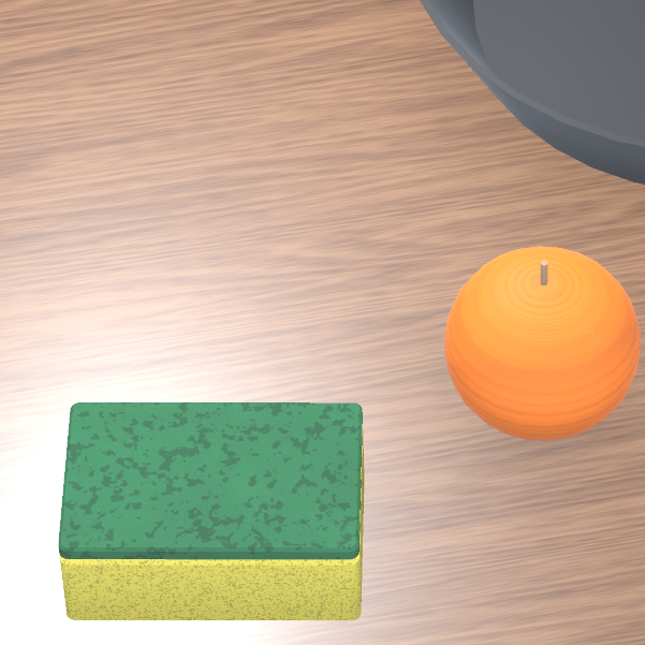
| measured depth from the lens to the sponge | 1.32 metres |
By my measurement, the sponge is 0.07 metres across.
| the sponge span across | 0.07 metres |
